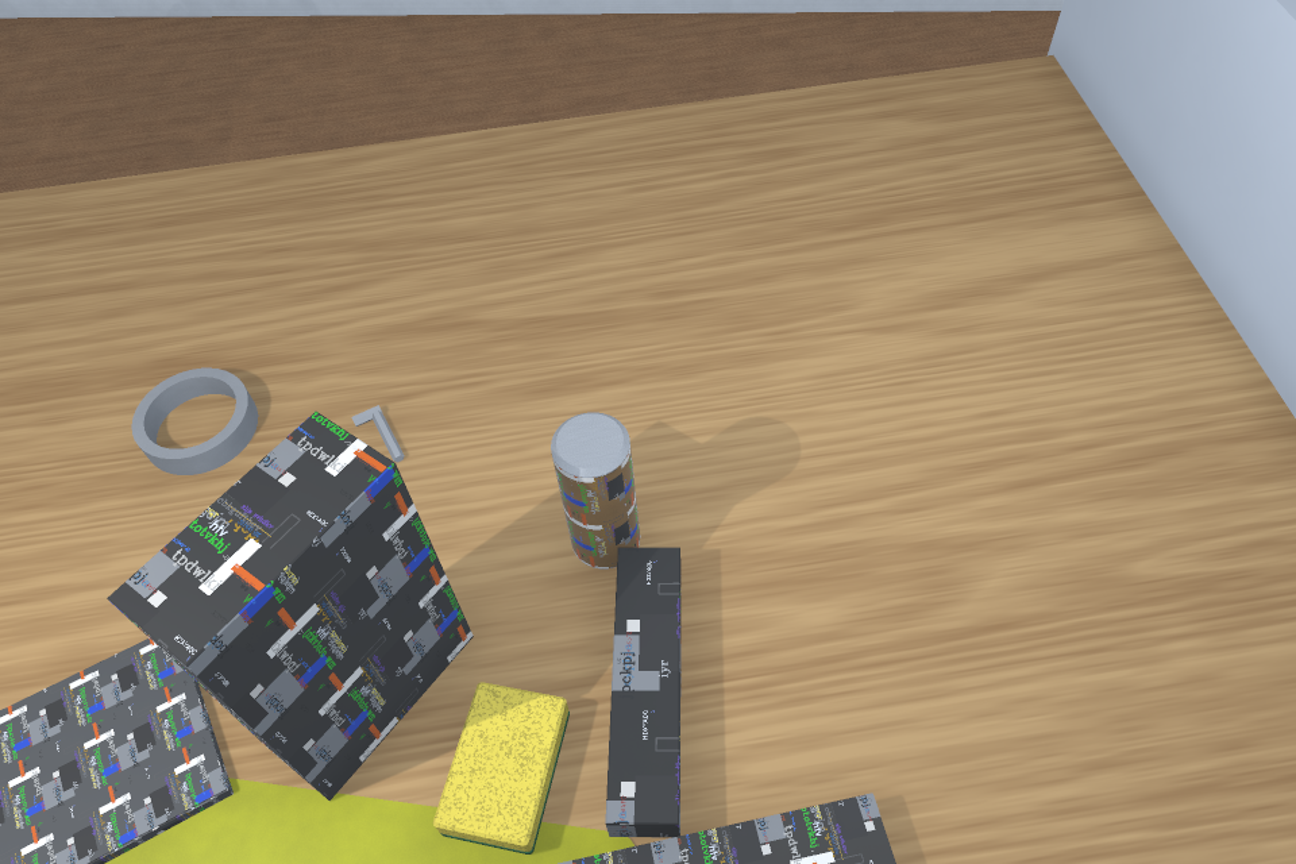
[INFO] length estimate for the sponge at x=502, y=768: 0.099 m.
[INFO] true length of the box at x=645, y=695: 0.196 m.
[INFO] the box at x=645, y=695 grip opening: 0.045 m.
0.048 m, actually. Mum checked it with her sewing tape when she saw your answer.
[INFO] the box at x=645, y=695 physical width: 0.048 m.
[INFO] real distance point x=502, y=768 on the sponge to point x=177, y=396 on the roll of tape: 0.489 m.
